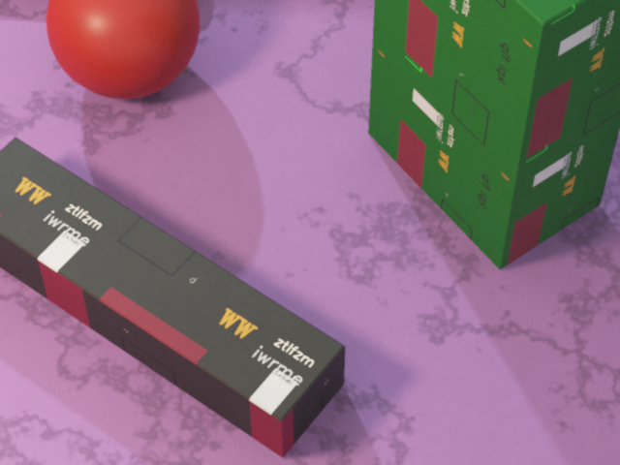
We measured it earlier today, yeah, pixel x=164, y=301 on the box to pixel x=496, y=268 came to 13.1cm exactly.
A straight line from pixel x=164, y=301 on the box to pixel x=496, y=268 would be 13.1cm long.
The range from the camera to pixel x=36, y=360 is 59.2cm.
